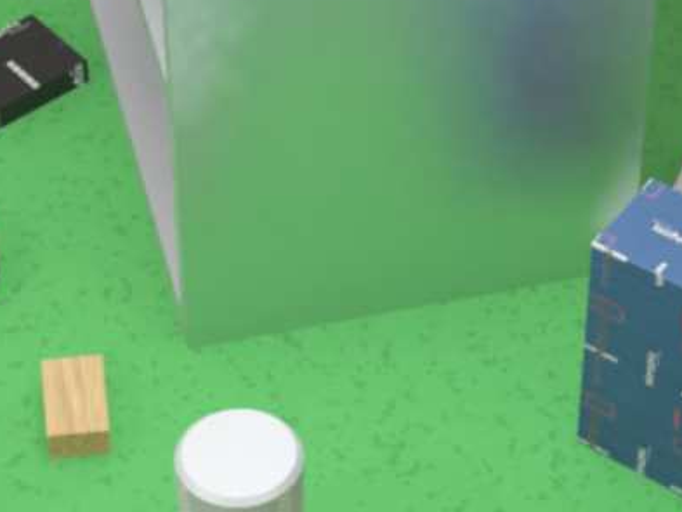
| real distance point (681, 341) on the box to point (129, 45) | 0.54 meters |
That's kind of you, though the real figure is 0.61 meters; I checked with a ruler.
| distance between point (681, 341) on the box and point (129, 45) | 0.61 meters |
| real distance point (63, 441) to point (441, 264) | 0.31 meters |
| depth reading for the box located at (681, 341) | 1.94 meters |
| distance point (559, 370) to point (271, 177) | 0.26 meters |
